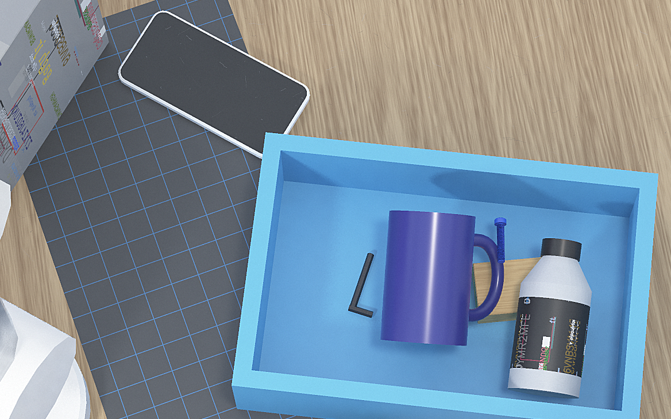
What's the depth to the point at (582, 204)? 1.81 metres
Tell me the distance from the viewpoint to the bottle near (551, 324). 1.73 metres
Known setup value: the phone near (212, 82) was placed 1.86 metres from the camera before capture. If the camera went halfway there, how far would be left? 0.93 metres
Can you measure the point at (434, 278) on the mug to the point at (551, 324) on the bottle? 0.09 metres
